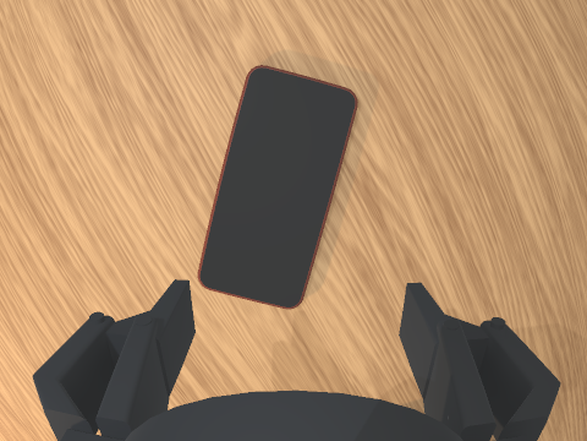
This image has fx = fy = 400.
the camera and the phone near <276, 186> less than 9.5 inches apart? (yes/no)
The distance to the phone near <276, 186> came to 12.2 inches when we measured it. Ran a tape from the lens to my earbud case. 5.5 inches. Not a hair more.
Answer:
no
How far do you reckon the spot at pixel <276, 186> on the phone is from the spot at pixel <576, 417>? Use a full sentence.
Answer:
The straight-line distance between the spot at pixel <276, 186> on the phone and the spot at pixel <576, 417> is 18.7 inches.
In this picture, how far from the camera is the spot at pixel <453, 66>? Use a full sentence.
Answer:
The camera is separated from the spot at pixel <453, 66> by 12.1 inches.
